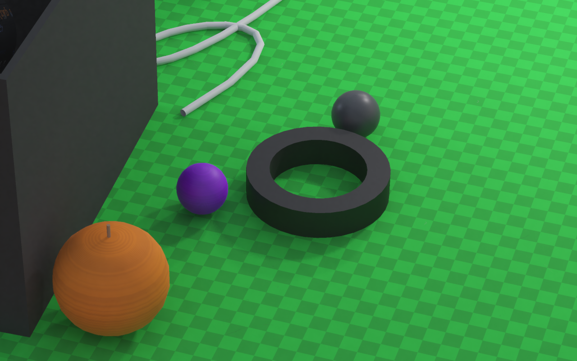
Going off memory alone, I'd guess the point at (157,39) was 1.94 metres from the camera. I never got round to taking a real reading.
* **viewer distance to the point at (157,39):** 1.65 metres
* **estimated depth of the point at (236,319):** 1.36 metres
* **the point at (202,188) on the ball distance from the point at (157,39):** 0.26 metres
